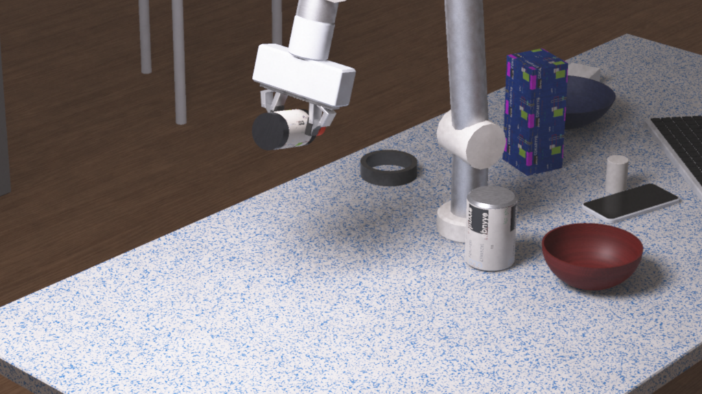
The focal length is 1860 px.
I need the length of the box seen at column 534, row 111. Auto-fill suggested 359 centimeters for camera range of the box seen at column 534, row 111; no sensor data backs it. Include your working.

Distance ≈ 305.4 cm
Opposite edges: (532, 174), (538, 49)
Size in the image = √((538 - 532)² + (174 - 49)²) = 125 px
Physical size = distance × size in the image / focal length = 305.4 × 125 / 1860 = 20.5 cm
